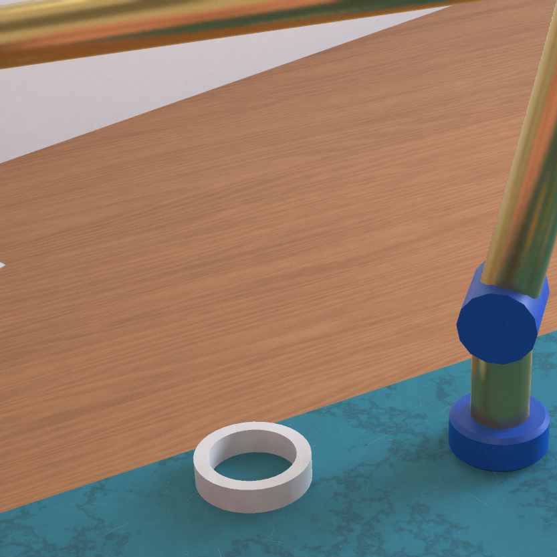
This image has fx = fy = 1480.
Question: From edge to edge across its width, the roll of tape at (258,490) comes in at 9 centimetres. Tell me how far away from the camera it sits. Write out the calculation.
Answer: Physical size ≈ 9.0 cm (given)
Edges: (194, 470), (311, 464)
Size in the image = sqrt((311 - 194)^2 + (470 - 464)^2) = 117 px
Distance = focal length * physical size / size in the image = 1480 * 9.0 / 117 = 113.8 cm
